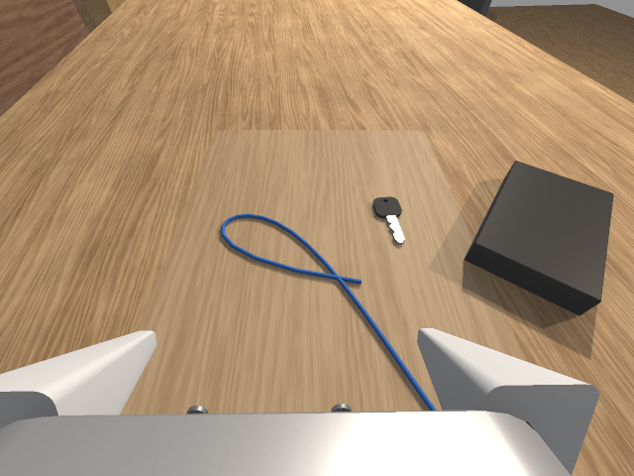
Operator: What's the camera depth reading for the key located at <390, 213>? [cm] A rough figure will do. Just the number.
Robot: 26
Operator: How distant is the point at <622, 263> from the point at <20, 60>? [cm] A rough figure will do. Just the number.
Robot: 94
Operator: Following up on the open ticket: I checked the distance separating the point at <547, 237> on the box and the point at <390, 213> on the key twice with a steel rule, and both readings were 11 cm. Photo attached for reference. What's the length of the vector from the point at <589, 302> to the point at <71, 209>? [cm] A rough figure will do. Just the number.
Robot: 39
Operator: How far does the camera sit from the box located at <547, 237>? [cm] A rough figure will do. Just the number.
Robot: 21
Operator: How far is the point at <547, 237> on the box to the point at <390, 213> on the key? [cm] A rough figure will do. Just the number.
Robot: 11
